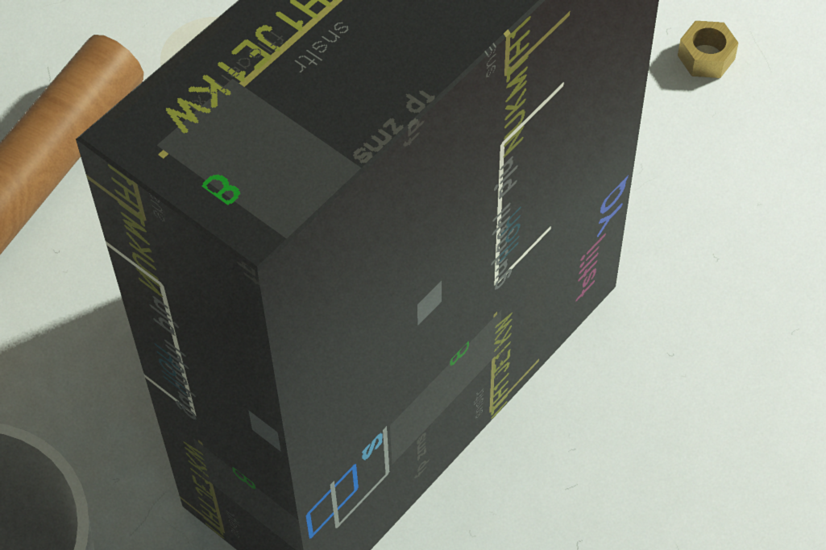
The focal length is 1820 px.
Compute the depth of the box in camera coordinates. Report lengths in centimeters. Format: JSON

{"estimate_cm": 44.7}

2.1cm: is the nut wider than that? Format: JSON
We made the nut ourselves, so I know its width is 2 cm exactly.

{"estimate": false}

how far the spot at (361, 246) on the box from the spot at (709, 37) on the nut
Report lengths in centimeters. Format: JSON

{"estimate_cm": 27.3}

